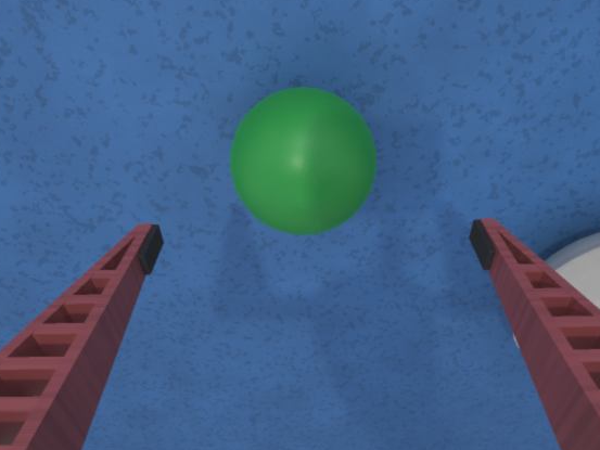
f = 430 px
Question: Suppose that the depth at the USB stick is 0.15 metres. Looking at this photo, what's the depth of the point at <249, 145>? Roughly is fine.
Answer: The depth is 0.17 metres.

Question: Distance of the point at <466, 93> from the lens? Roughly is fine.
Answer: 0.21 metres, roughly.

